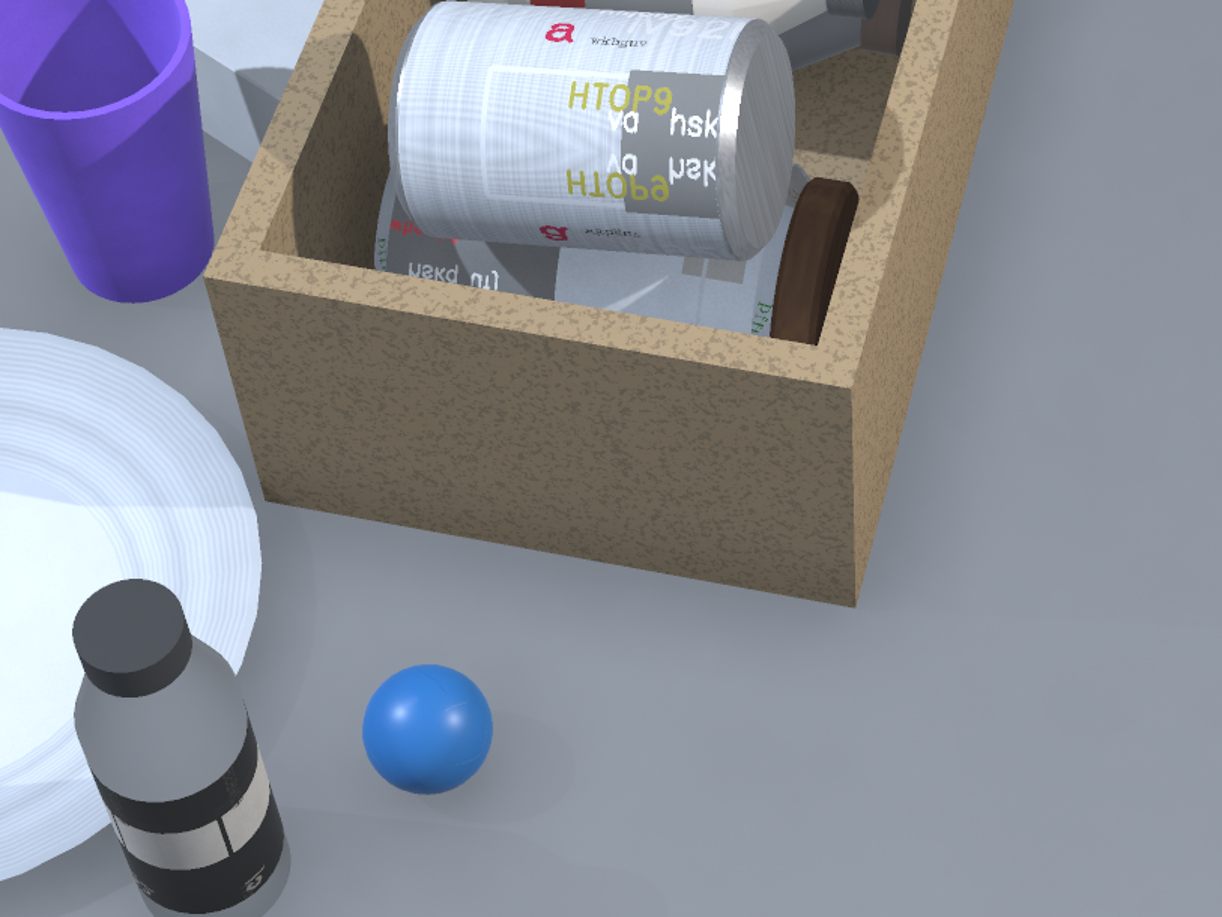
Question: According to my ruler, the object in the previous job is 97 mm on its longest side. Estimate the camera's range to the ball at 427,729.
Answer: 969 mm

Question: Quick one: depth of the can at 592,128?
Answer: 957 mm

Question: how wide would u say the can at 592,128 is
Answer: 73 mm

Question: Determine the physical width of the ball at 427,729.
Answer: 39 mm

